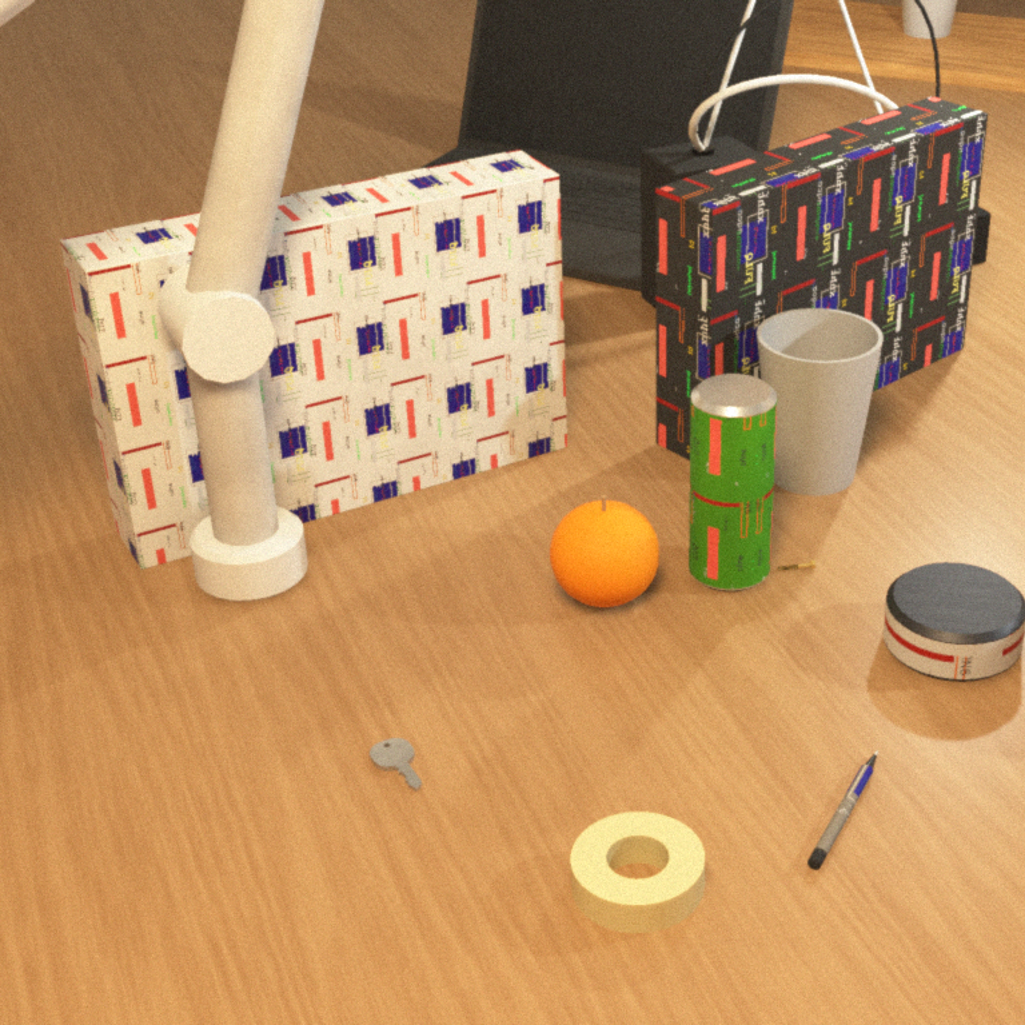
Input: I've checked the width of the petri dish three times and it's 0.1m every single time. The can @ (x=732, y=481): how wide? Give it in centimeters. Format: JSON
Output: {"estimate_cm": 5.1}
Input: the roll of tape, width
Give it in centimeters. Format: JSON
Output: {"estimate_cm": 6.6}
